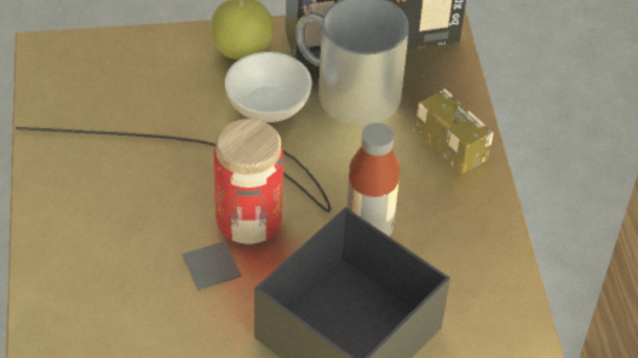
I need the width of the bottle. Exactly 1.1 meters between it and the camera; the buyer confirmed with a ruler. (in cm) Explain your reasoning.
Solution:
Depth ≈ 110.0 cm (from the question)
Opposite edges: (349, 176), (397, 181)
Span in the image = sqrt((397 - 349)^2 + (181 - 176)^2) = 48 px
Focal length ≈ 1390 px
Real span = depth * span in the image / focal length = 110.0 * 48 / 1390 = 3.8 cm
